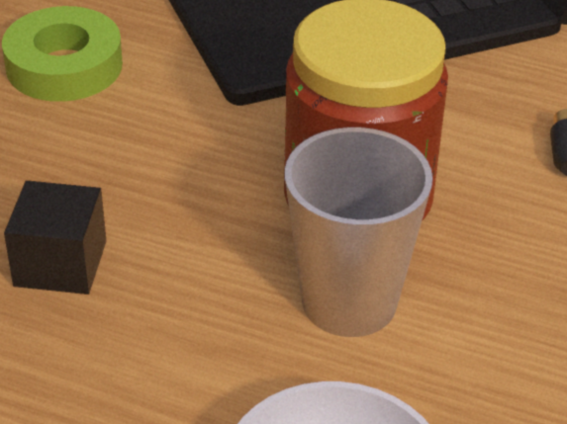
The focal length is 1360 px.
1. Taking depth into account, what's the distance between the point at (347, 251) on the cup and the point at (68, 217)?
14 cm.
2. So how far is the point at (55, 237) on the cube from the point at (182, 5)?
24 cm.
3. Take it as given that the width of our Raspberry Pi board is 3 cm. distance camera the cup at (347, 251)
59 cm.
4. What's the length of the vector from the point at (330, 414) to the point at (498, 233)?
16 cm.
